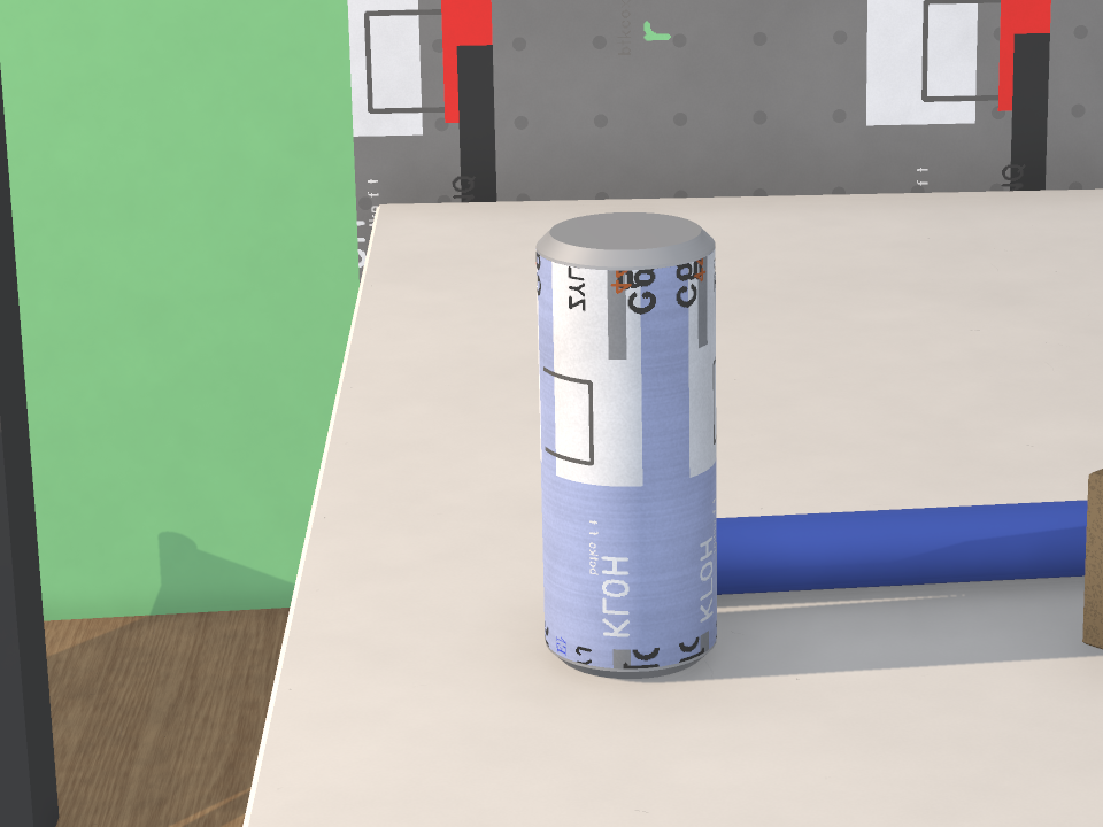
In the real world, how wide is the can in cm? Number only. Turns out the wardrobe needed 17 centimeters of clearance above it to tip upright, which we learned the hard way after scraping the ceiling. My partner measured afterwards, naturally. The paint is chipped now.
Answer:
5
